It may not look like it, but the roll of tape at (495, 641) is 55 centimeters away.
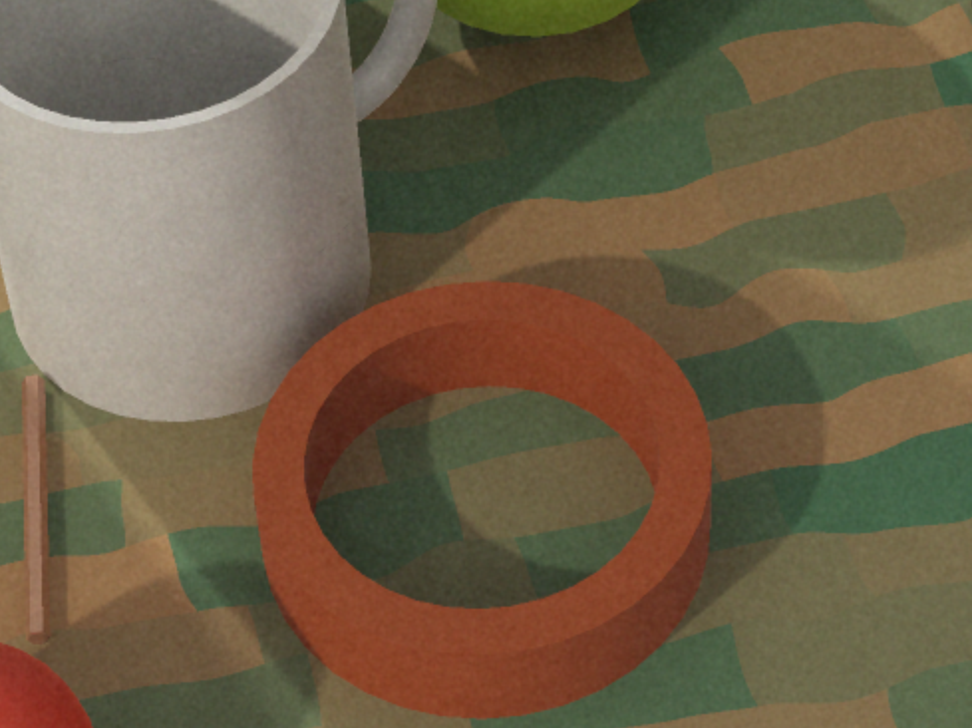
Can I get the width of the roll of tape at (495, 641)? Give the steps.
Distance = 55.0 cm (given)
Edge pixels: (255, 499), (710, 499)
Apparent size = 710 - 255 = 455 px
Focal length ≈ 3170 px
True size = distance * apparent size / focal length = 55.0 * 455 / 3170 = 7.9 cm
